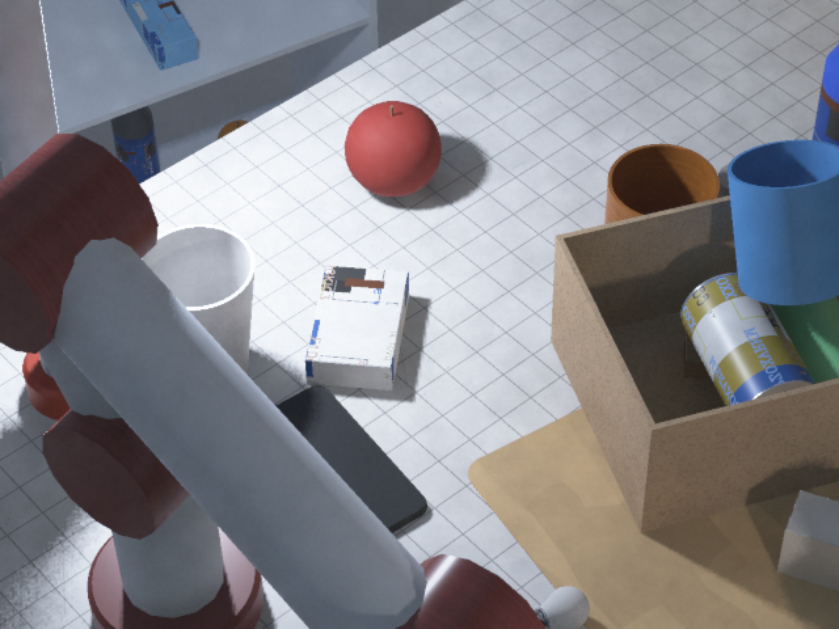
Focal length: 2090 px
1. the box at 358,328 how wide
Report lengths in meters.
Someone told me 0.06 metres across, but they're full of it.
0.07 metres
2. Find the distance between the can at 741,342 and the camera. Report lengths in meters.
1.55 metres
